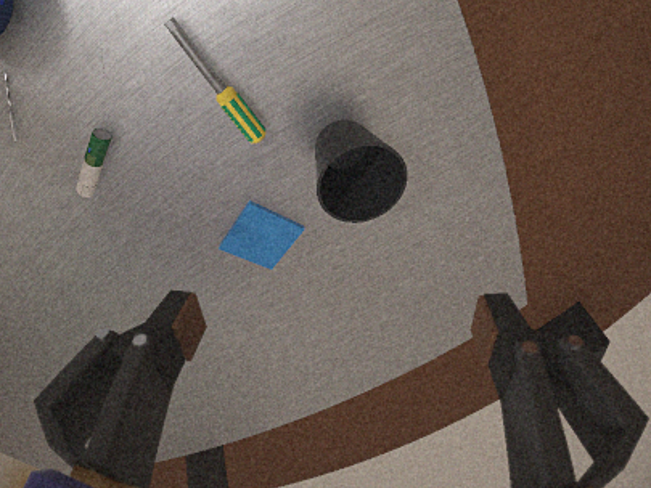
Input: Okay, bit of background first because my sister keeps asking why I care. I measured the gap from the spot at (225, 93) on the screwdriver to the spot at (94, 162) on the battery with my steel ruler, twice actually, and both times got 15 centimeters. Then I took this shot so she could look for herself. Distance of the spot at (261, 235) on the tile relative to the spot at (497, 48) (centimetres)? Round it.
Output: 107
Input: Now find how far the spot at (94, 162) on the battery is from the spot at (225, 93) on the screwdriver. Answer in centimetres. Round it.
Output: 15
